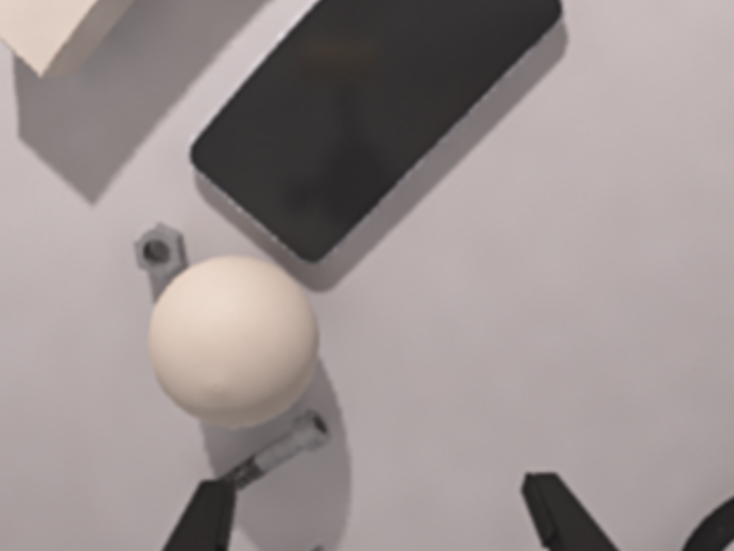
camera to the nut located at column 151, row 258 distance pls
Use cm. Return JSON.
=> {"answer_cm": 22.6}
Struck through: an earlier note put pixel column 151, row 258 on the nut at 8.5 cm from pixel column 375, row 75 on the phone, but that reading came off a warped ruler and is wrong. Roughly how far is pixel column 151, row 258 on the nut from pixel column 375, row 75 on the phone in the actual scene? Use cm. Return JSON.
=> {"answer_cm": 12}
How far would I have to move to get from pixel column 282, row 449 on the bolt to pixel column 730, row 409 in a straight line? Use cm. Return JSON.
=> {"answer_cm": 26}
